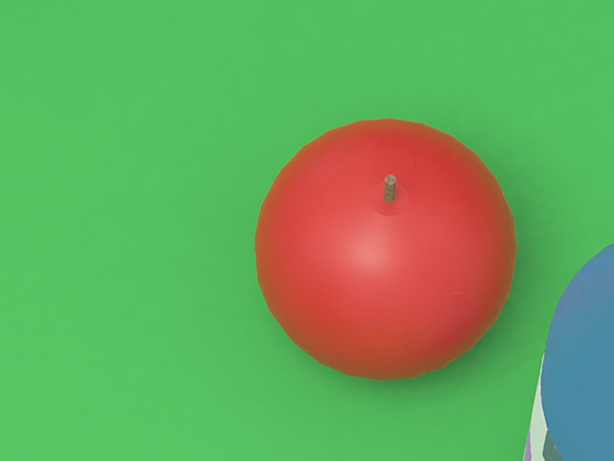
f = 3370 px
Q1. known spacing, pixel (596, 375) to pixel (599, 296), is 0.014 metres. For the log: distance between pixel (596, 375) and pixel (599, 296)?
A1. It comes to 0.014 metres.

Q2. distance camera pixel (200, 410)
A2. 0.706 metres from the camera.

